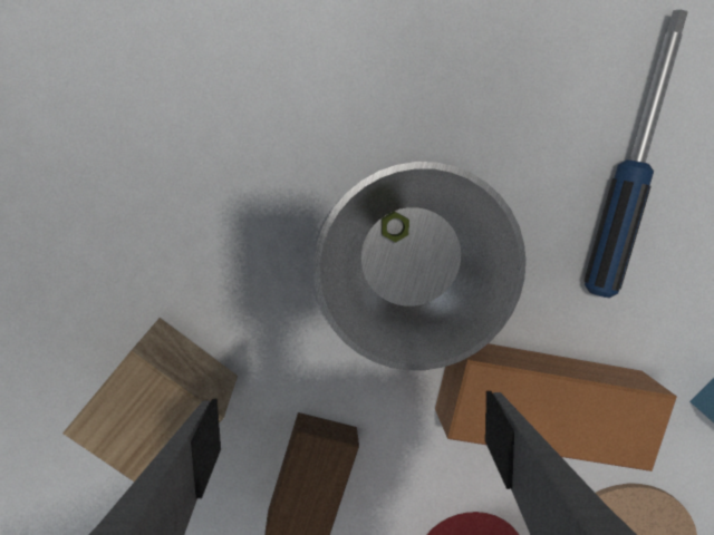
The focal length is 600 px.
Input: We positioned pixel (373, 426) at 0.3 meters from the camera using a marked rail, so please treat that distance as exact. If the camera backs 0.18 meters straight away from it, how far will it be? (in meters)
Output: 0.48 meters
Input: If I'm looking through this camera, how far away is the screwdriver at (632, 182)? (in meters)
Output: 0.27 meters
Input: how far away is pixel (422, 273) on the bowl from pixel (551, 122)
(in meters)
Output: 0.09 meters
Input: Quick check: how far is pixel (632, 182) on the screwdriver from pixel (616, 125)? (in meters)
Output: 0.03 meters
